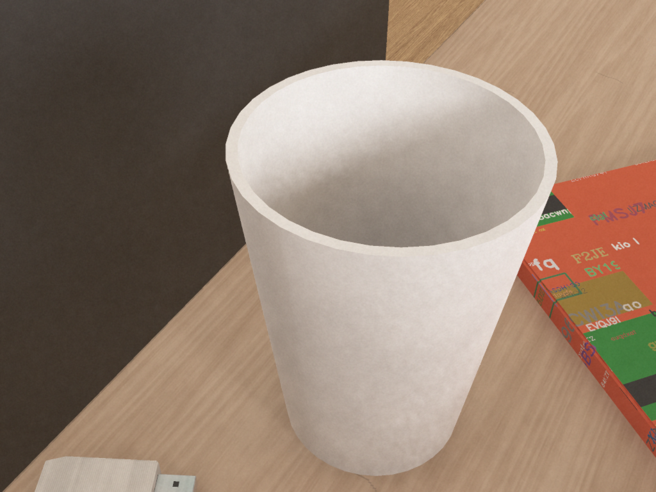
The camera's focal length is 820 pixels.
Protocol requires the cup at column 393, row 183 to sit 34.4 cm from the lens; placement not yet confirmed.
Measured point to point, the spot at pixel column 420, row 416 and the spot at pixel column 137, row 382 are 10.8 cm apart.
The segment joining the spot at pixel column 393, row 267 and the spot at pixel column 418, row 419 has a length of 7.3 cm.
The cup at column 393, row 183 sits 26.1 cm from the camera.
